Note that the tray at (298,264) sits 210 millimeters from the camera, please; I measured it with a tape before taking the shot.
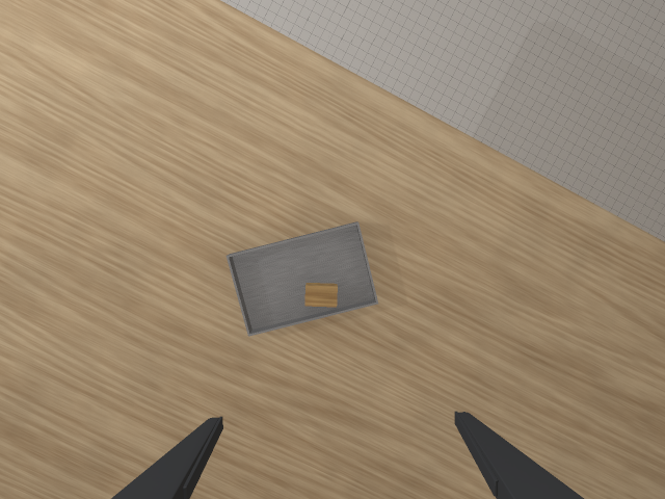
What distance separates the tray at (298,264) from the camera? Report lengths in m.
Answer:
It's 0.21 m, as stated.
